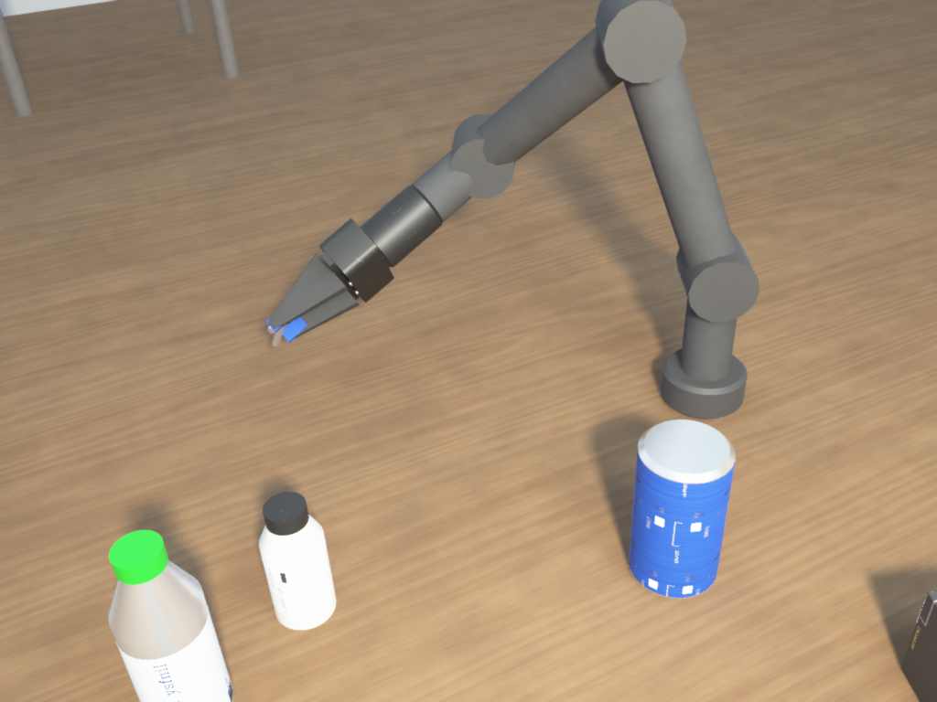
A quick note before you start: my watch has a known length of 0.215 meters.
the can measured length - 0.132 meters
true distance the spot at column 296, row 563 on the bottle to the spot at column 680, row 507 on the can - 0.265 meters
